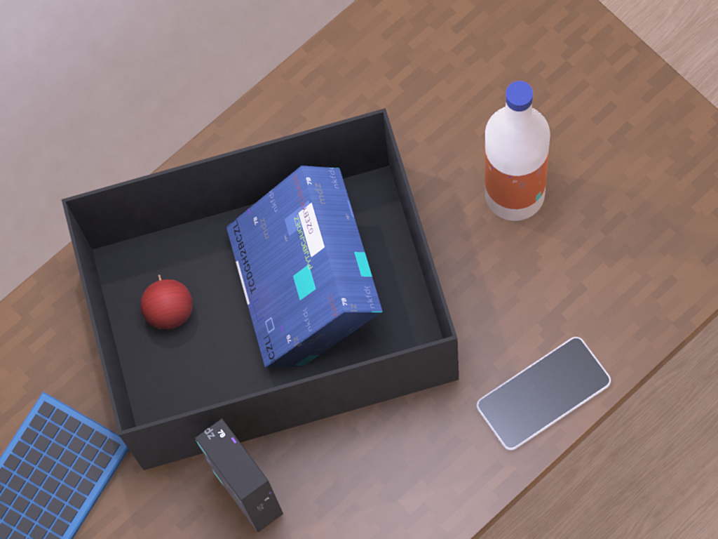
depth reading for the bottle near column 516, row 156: 2.24 m.
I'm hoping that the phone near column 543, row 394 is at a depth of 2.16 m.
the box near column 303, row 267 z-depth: 2.29 m.
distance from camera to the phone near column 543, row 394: 2.34 m.
